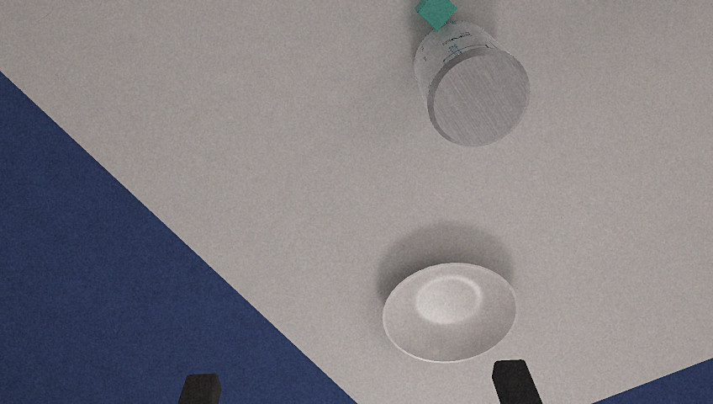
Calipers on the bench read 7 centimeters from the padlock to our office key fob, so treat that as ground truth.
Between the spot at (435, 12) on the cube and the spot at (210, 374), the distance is 34.9 centimeters.
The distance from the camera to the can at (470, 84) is 33.7 centimeters.
